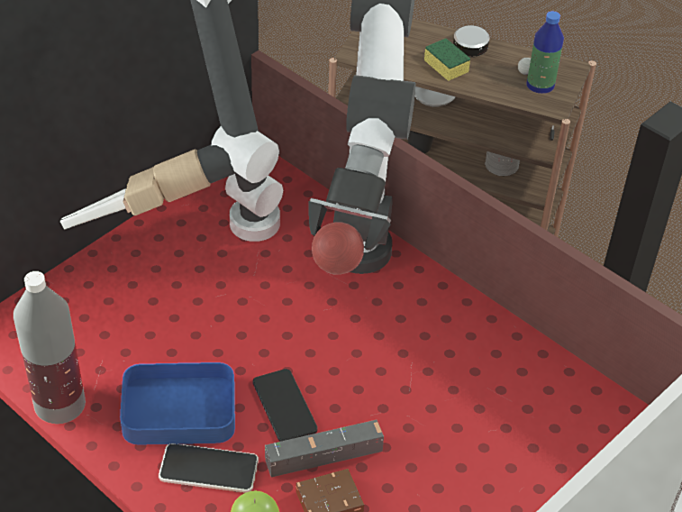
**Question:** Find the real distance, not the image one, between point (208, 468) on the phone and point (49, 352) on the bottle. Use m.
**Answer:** 0.32

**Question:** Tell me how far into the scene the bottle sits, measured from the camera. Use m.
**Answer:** 2.13

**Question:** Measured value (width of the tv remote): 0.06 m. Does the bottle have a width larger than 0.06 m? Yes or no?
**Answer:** yes

